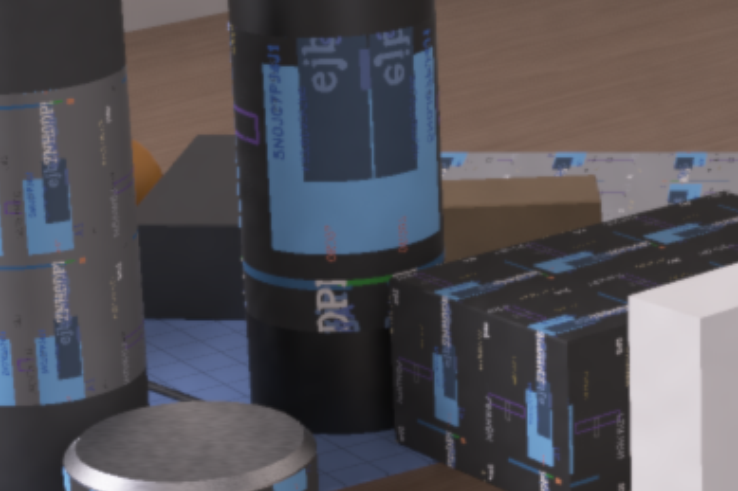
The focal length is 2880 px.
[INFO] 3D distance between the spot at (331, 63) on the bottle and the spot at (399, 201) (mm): 59
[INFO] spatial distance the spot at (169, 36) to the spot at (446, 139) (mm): 313
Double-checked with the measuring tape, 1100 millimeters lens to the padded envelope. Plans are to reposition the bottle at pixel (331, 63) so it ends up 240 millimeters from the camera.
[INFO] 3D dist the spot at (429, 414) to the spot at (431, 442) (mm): 11
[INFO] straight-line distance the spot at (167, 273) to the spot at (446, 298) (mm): 219
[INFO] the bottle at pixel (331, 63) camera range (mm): 1024
